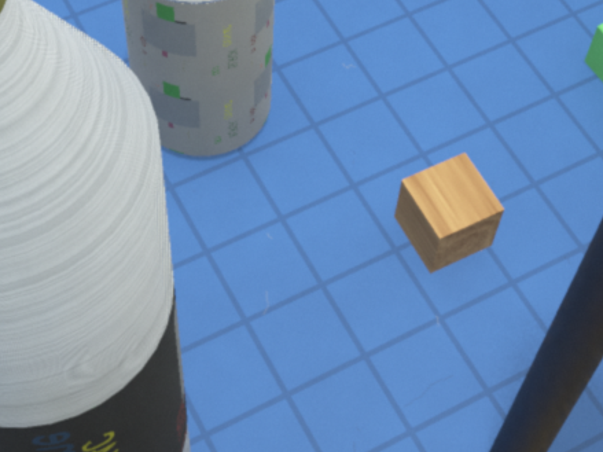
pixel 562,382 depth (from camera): 420 mm
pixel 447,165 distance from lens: 558 mm
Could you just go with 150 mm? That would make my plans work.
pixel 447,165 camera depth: 558 mm
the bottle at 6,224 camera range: 286 mm
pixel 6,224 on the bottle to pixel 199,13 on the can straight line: 228 mm
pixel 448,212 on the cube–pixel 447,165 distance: 24 mm
